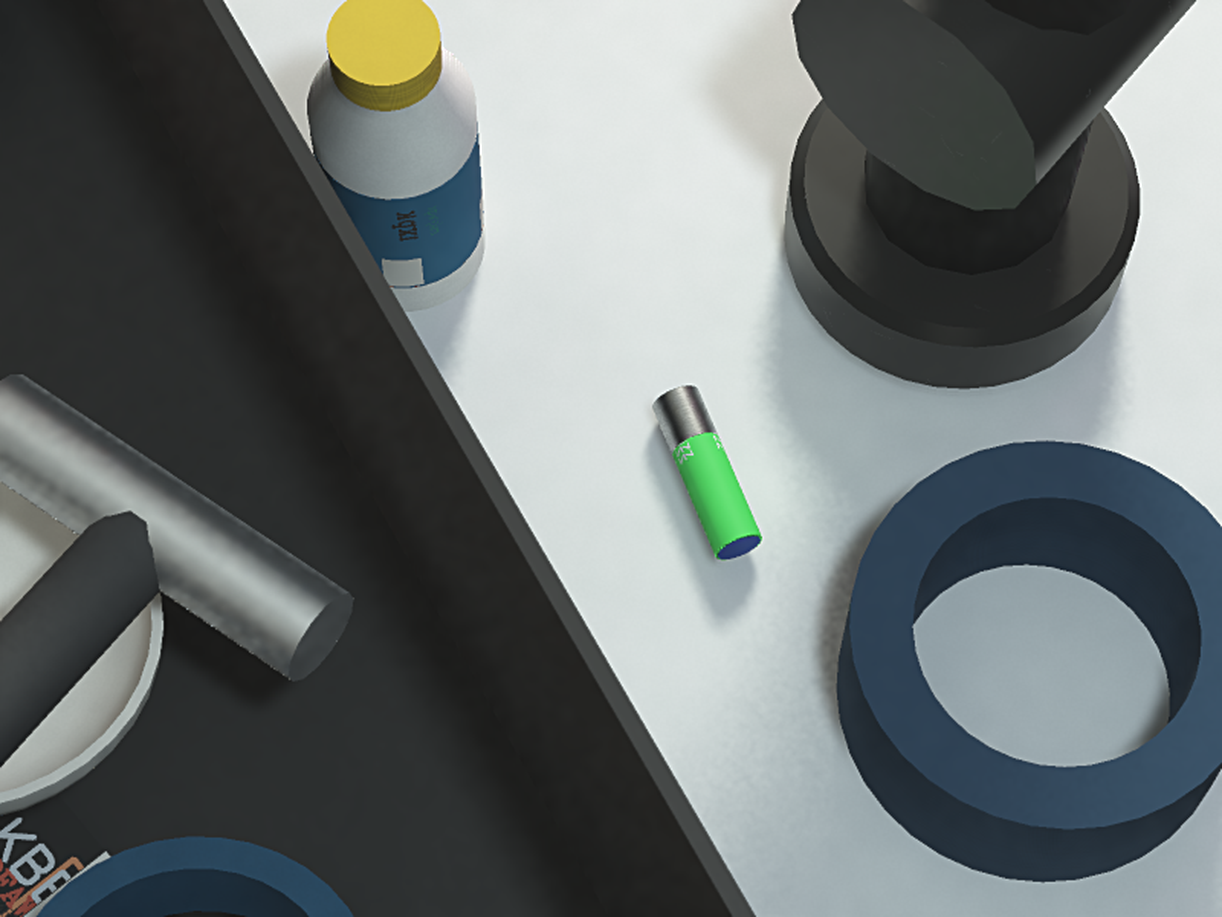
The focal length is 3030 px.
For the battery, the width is 1.4 cm.
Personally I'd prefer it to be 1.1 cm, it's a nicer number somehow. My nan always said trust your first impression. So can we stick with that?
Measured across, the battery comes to 1.4 cm.
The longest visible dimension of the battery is 5.2 cm.
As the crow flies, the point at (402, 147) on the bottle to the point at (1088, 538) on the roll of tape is 21.6 cm.
